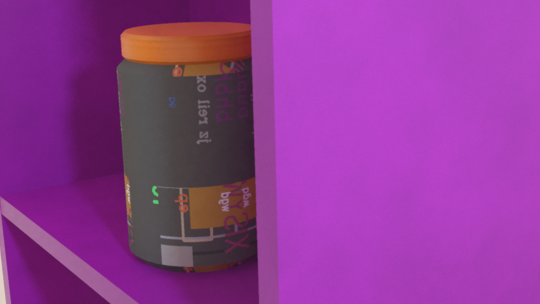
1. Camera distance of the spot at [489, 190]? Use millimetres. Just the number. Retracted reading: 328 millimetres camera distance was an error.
370
